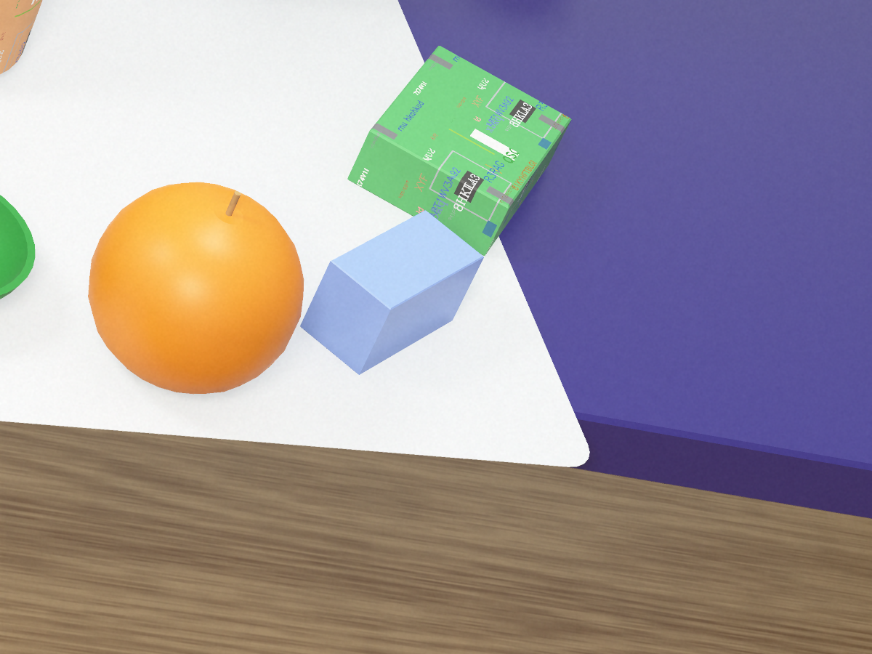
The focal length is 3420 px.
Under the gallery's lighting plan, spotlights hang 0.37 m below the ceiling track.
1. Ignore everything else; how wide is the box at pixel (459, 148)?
roughly 0.07 m
